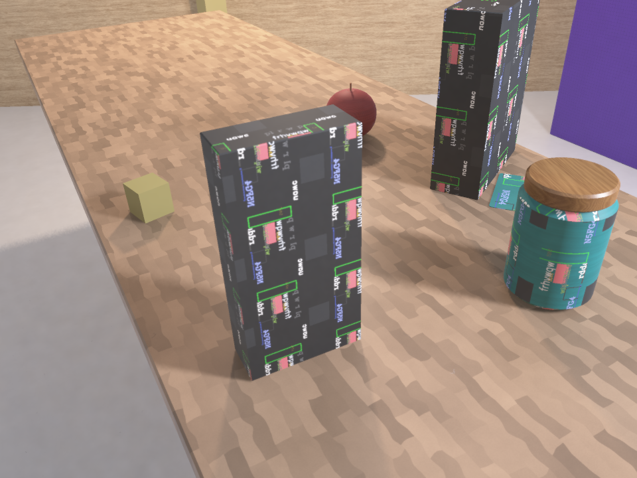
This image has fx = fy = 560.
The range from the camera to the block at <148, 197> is 23.8 inches.
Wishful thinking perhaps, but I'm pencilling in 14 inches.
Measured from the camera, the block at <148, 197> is 23.8 inches away.
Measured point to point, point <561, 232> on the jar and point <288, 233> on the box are 8.3 inches apart.
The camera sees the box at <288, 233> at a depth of 14.3 inches.
